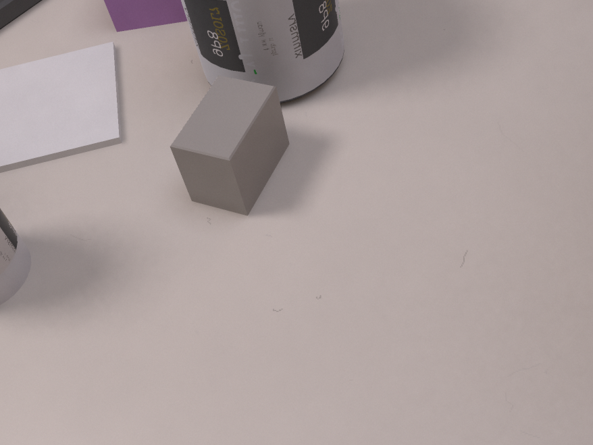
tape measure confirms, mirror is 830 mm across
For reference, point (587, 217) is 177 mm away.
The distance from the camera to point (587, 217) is 177 mm.
